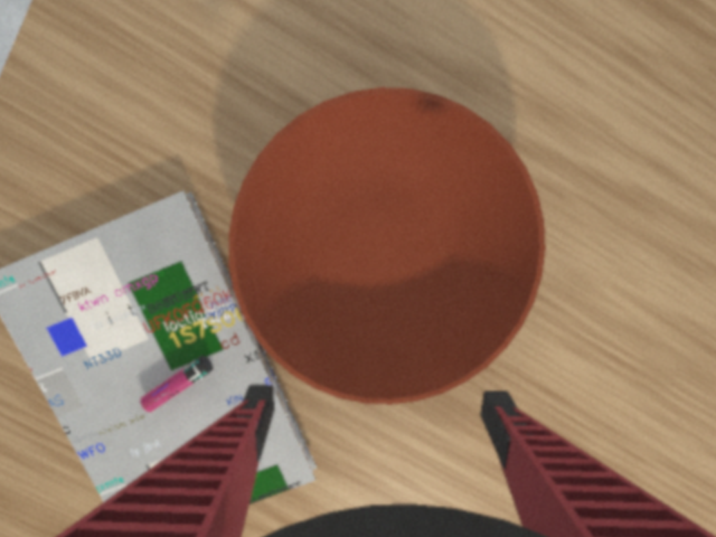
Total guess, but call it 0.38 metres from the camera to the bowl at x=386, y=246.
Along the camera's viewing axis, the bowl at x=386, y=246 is 0.246 metres out.
